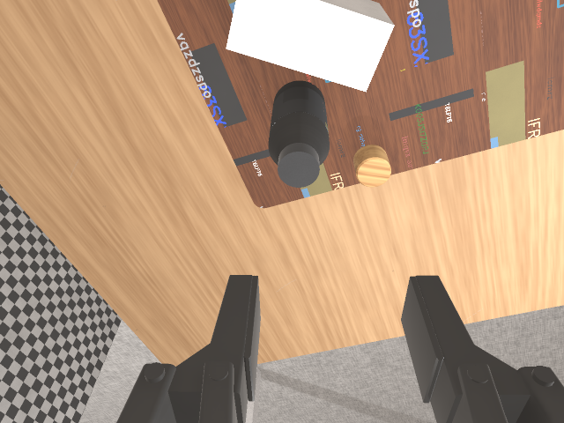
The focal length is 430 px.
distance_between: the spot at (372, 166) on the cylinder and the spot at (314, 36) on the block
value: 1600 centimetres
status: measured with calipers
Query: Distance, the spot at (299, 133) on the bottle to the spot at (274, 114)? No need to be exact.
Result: ~5 centimetres
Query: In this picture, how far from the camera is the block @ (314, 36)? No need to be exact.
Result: Around 29 centimetres.
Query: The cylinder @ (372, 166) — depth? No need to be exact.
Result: That's 40 centimetres.
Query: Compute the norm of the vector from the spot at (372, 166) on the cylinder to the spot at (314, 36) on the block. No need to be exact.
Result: It looks closer to 15 centimetres, so I'd double-check that 1600 centimetres.
